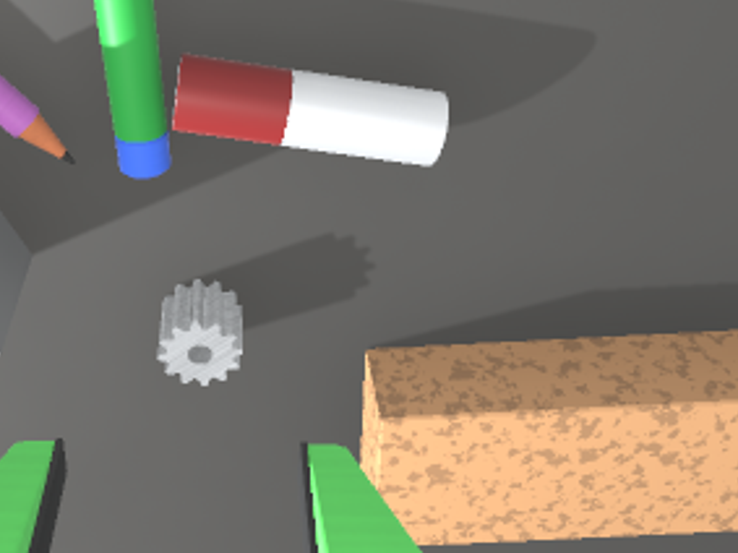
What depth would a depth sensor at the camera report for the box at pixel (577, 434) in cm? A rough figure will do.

About 25 cm.

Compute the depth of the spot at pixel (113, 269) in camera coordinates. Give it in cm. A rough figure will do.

About 23 cm.

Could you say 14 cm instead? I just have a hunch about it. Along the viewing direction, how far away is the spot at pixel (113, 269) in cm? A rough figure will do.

About 23 cm.

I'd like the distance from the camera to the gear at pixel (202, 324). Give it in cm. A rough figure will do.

About 23 cm.

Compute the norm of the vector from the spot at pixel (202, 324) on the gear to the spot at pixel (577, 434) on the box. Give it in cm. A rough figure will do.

About 11 cm.

